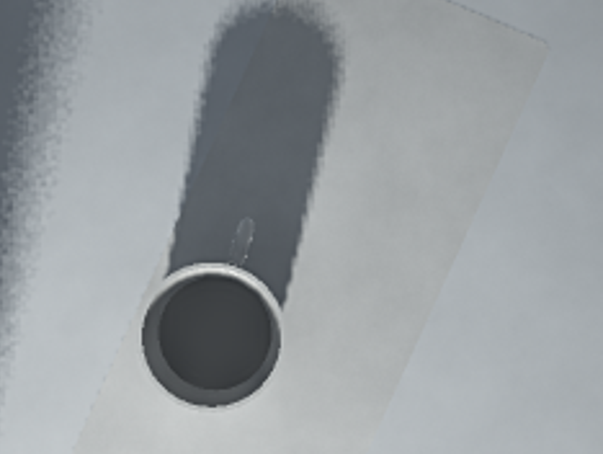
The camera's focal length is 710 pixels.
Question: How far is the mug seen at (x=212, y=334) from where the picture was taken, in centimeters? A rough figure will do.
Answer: The z-distance from the camera to the mug seen at (x=212, y=334) is 52cm.

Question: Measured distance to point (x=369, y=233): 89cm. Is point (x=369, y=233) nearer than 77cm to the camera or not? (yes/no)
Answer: No.

